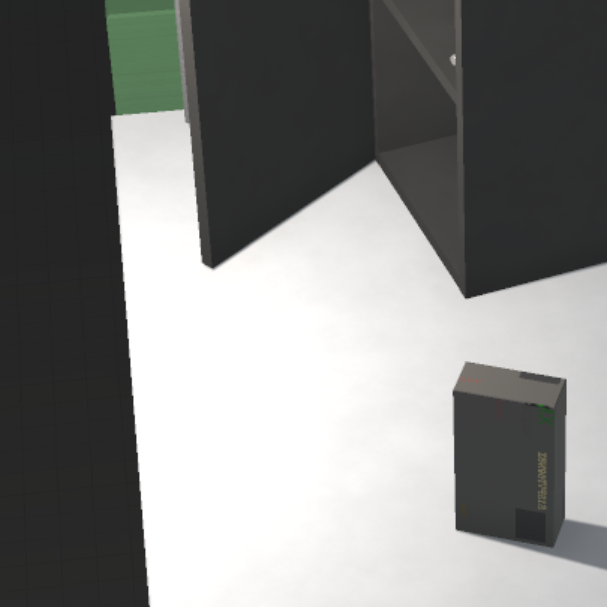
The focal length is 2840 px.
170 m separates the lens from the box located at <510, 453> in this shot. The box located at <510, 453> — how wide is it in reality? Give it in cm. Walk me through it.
170 m can't be right, so I'll go by the picture.
Distance from the camera: about 238.7 cm
Endpoints: (455, 453), (564, 455)
Apparent size = sqrt((564 - 455)^2 + (455 - 453)^2) = 109 px
Real size = distance from the camera * apparent size / focal length = 238.7 * 109 / 2840 = 9.2 cm
